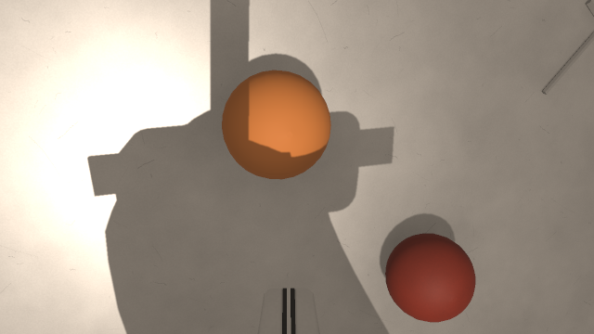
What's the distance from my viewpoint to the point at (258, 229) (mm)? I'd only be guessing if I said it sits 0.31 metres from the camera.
around 270 mm
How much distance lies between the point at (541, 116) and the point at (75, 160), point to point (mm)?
around 301 mm
